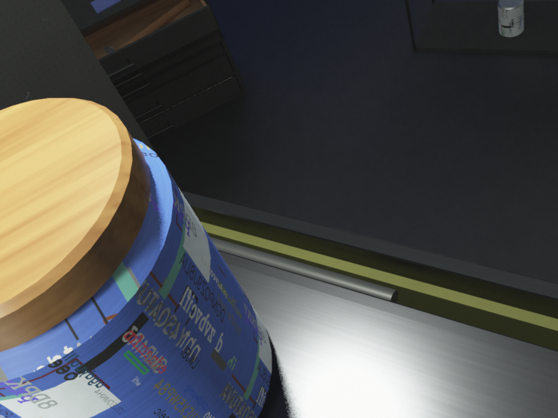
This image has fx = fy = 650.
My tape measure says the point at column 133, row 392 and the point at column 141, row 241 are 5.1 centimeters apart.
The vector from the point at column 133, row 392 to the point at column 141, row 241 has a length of 5.1 centimeters.
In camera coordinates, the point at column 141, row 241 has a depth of 19.6 centimeters.
